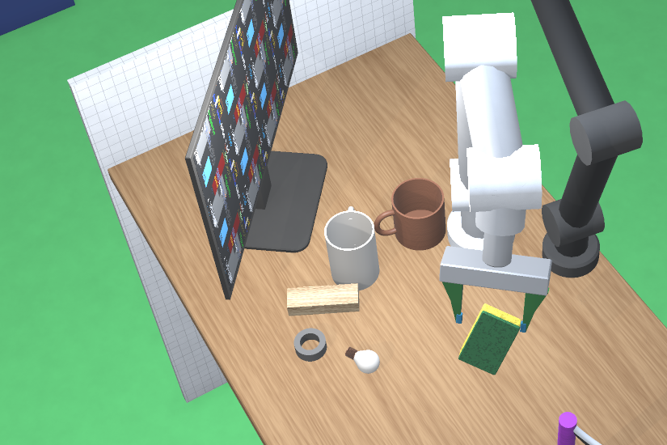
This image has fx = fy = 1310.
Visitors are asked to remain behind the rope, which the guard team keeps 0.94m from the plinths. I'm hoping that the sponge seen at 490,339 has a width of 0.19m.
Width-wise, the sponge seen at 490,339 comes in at 0.06m.
